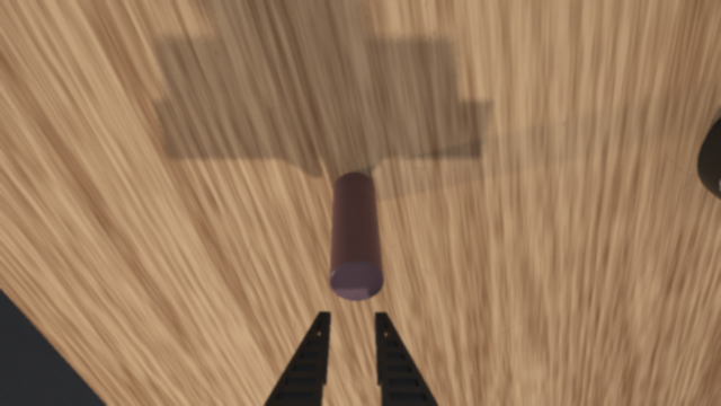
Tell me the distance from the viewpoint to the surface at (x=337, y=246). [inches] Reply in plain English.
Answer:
Close to 6.2 in.
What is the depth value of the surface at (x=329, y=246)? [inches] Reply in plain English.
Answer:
It's about 8.6 in away.
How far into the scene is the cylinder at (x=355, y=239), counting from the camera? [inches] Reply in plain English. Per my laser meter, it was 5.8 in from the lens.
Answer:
5.8 in, going by the figure you gave.
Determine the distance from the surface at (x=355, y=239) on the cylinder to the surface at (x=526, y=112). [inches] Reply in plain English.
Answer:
Straight line: 3.2 in.
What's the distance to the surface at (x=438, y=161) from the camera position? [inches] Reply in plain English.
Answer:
7.2 in.
